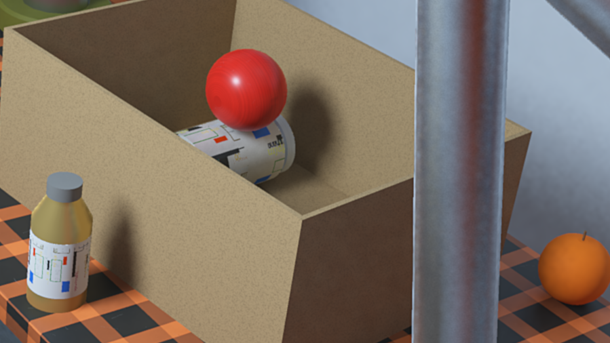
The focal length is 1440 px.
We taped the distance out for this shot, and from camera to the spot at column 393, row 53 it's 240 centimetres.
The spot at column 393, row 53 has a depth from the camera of 240 centimetres.
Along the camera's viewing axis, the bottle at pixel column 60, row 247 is 142 centimetres out.
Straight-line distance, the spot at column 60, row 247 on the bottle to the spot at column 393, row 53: 109 centimetres.
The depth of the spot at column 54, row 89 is 152 centimetres.
